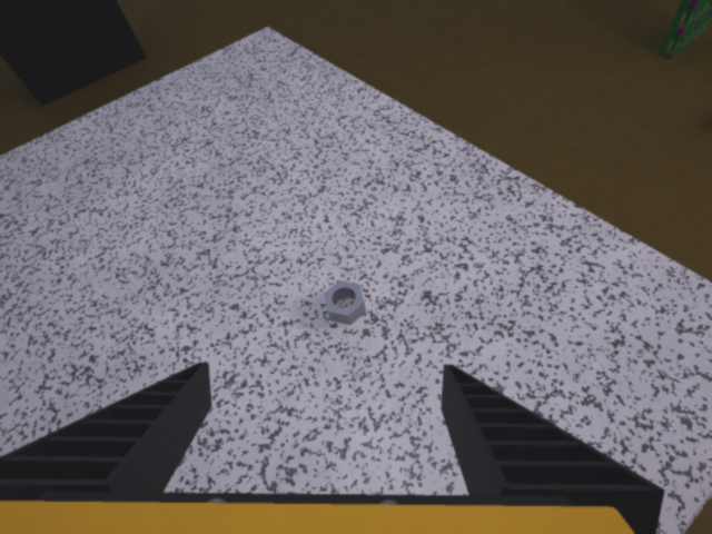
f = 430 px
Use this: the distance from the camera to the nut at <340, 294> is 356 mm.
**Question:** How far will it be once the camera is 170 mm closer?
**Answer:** 186 mm

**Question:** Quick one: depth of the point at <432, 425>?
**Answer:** 293 mm

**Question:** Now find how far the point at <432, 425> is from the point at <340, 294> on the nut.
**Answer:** 124 mm

